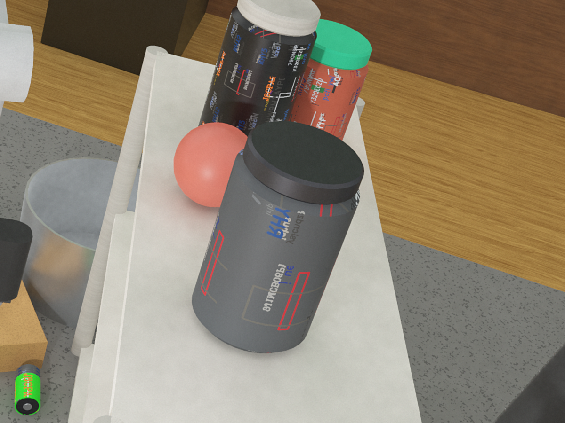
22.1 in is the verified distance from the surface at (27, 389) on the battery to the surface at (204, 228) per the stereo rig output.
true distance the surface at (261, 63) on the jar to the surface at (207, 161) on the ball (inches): 5.2
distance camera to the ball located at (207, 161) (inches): 44.4
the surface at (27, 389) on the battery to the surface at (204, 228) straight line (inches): 22.1
